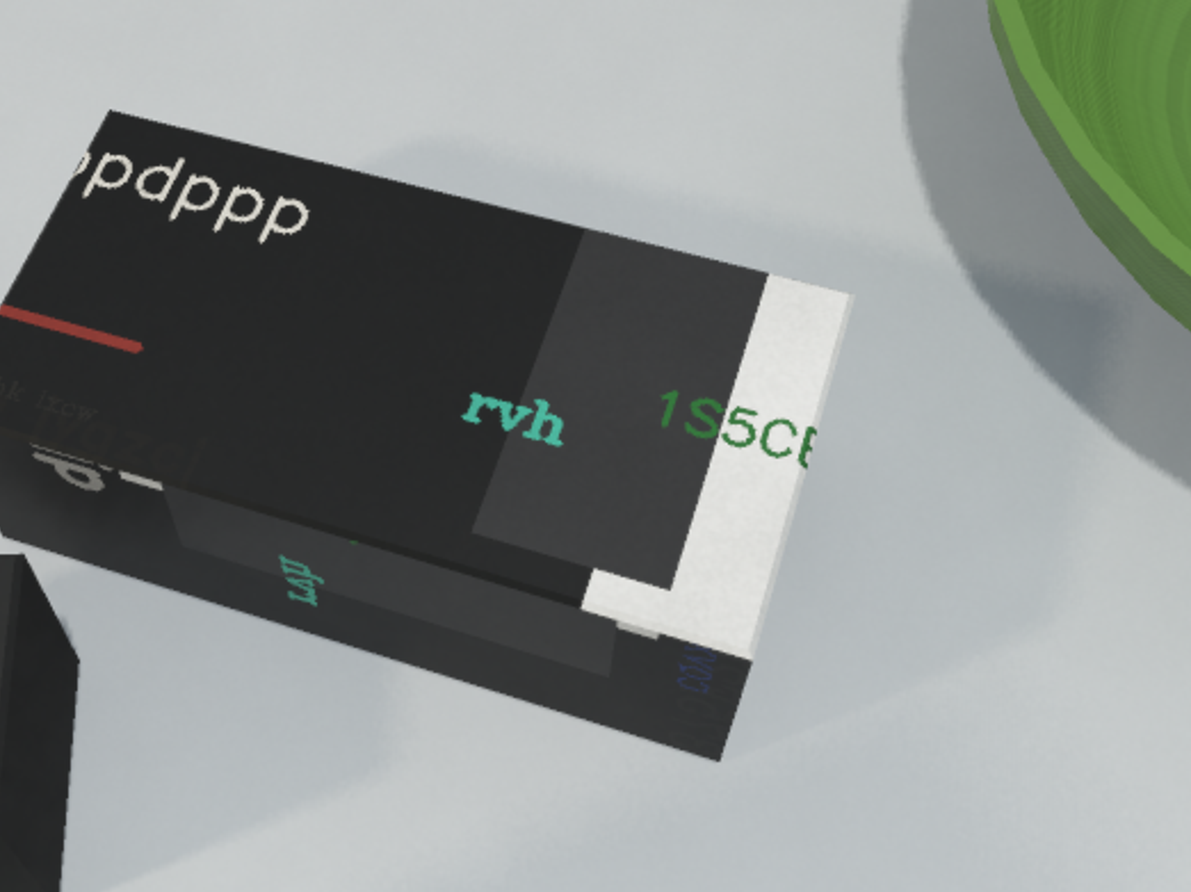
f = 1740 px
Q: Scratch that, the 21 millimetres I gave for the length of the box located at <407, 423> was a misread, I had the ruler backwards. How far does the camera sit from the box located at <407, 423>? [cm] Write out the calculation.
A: Actual size ≈ 10.4 cm
Edge pixels: (13, 286), (788, 528)
Size in the image = √((788 − 13)² + (528 − 286)²) = 812 px
Depth = focal length × actual size / size in the image = 1740 × 10.4 / 812 = 22.3 cm
